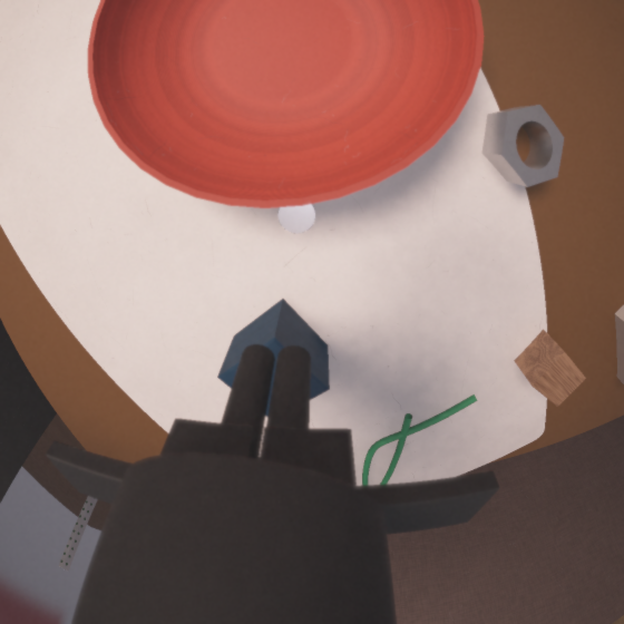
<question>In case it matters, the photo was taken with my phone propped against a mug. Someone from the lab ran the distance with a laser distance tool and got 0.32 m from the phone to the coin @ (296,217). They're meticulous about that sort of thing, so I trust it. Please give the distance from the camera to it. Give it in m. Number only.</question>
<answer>0.32</answer>
